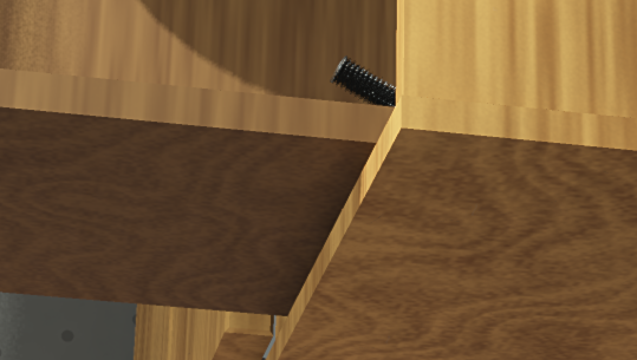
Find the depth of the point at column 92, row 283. Around 490 mm
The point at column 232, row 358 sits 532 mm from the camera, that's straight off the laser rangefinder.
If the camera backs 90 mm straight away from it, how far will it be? 622 mm
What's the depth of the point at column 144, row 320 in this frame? Around 748 mm
